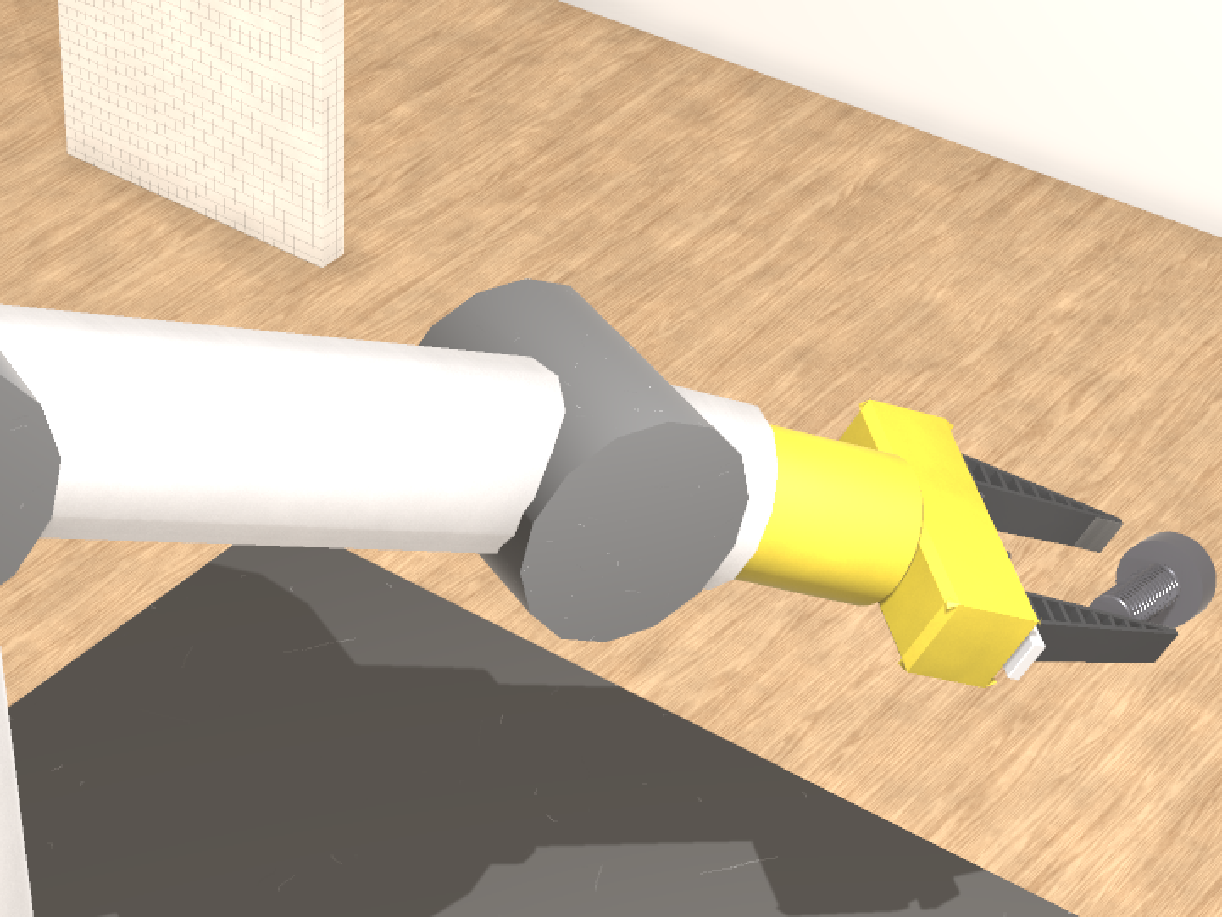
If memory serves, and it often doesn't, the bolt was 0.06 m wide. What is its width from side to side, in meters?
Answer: approximately 0.04 m
